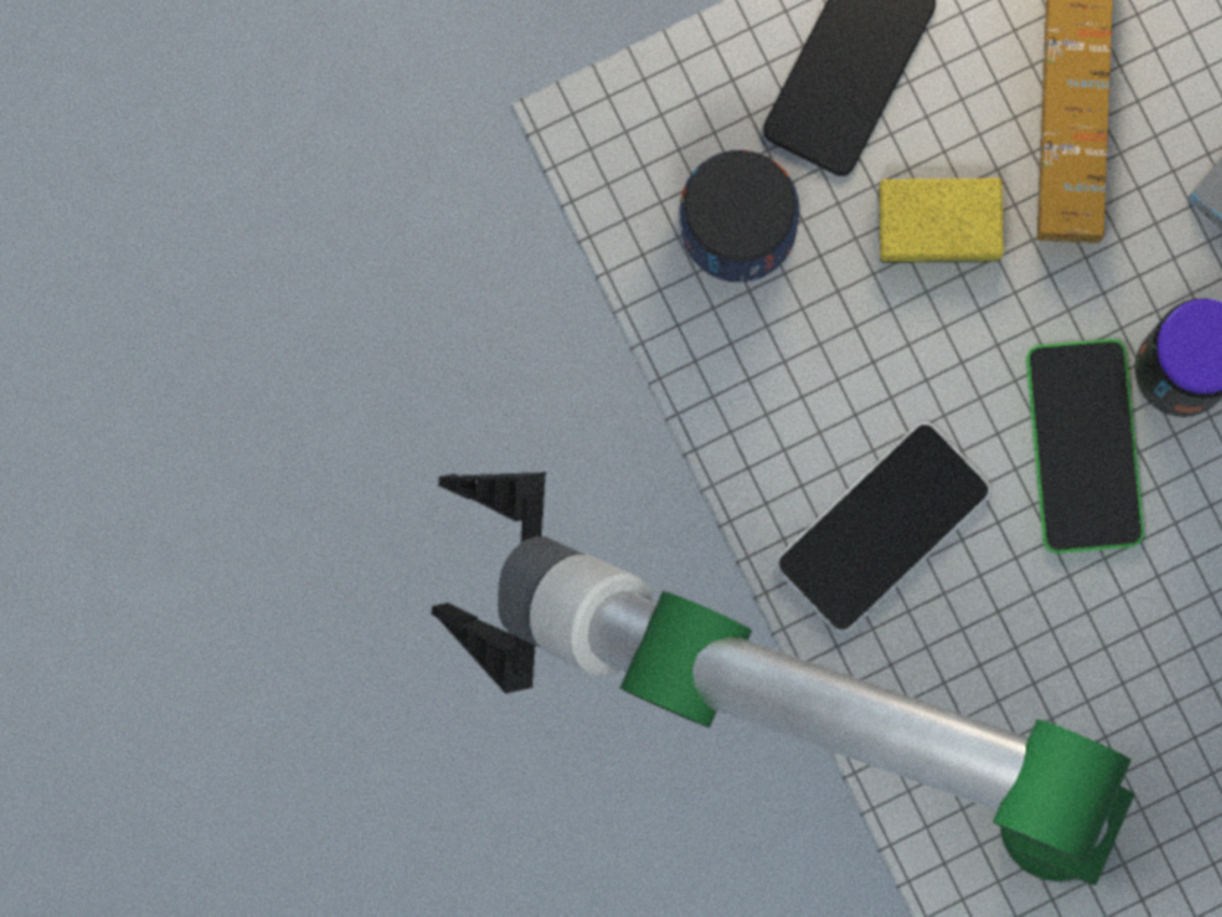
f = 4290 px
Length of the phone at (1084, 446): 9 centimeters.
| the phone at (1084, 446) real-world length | 9 centimeters |
